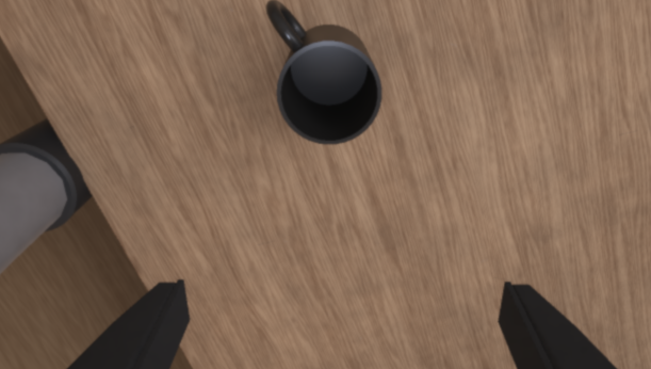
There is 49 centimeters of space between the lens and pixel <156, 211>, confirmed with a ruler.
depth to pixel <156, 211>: 49 centimeters
